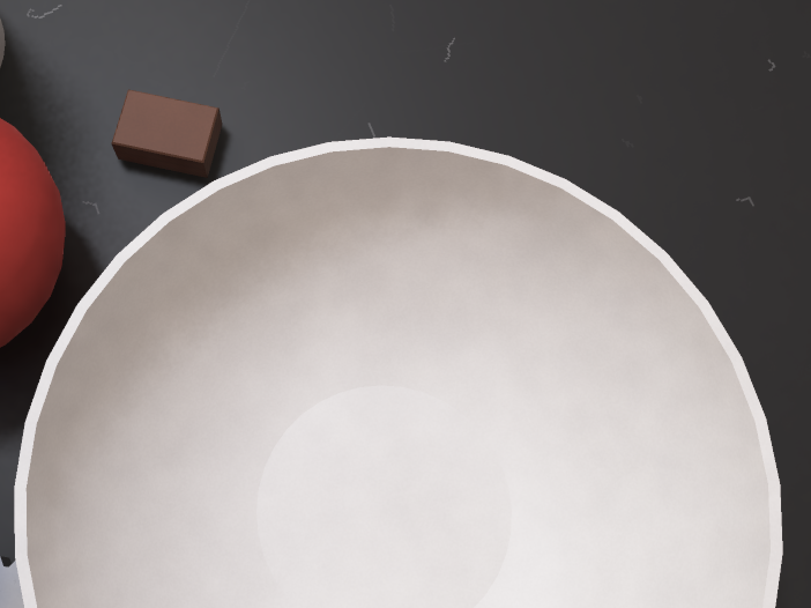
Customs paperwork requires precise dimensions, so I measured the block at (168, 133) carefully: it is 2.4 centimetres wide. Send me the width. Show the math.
True size = 2.4 cm (as stated)
No estimate is needed, so the answer is 2.4 cm.
